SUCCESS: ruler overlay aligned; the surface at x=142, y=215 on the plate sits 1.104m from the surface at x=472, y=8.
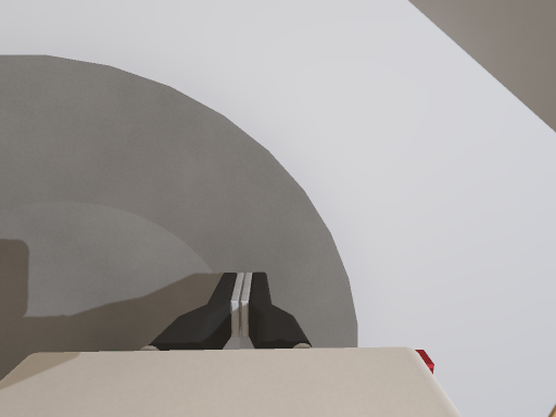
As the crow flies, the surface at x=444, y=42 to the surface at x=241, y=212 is 0.093m.
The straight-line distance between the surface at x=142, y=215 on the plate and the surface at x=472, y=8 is 1.104m.
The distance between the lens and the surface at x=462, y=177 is 0.117m.
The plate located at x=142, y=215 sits 0.1m from the camera.
